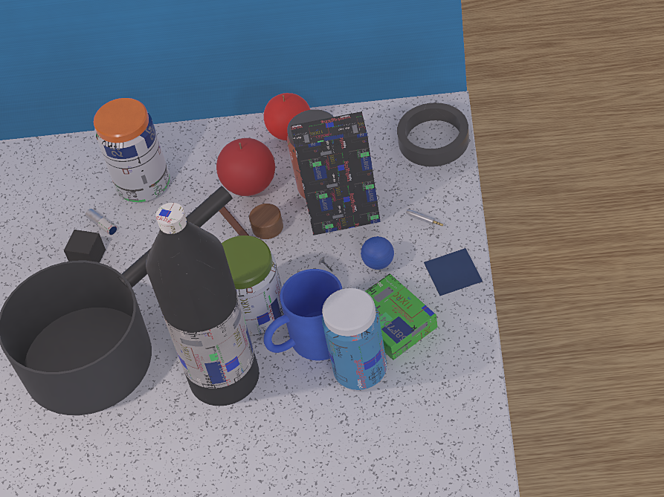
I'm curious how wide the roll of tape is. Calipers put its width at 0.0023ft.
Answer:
That 0.0023ft doesn't fit this picture. I'd estimate 0.3ft.
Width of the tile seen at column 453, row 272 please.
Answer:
0.2ft
